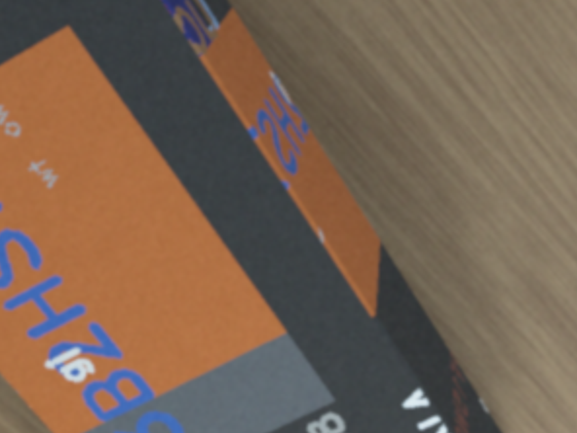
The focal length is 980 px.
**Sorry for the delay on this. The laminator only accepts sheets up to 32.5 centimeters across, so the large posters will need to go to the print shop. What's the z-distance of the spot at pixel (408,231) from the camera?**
25.4 centimeters

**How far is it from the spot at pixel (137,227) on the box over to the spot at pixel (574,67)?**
10.9 centimeters

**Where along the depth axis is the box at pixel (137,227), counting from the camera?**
21.7 centimeters

